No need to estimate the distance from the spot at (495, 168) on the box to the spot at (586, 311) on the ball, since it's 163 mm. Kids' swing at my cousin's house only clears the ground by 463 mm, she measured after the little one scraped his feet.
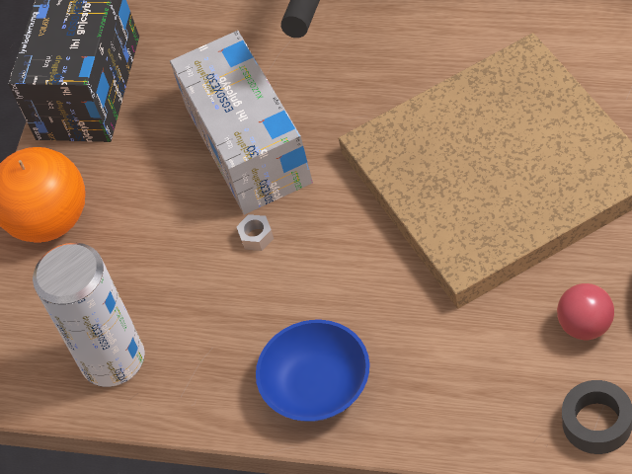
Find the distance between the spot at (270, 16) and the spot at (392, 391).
408 mm.

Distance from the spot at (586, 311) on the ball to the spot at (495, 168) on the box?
163 mm.

